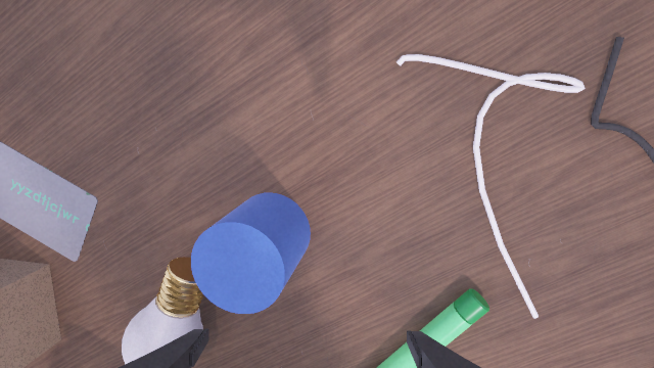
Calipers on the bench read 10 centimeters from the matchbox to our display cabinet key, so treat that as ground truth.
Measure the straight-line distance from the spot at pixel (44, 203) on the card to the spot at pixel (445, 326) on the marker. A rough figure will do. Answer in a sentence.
The spot at pixel (44, 203) on the card and the spot at pixel (445, 326) on the marker are 27 centimeters apart.

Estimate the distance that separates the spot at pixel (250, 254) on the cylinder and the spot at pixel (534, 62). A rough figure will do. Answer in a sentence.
The Euclidean distance from the spot at pixel (250, 254) on the cylinder to the spot at pixel (534, 62) measures 17 centimeters.

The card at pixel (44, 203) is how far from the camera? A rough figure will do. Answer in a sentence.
Measured from the camera, the card at pixel (44, 203) is 27 centimeters away.

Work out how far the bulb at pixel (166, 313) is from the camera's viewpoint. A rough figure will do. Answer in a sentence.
In camera coordinates, the bulb at pixel (166, 313) has a depth of 23 centimeters.

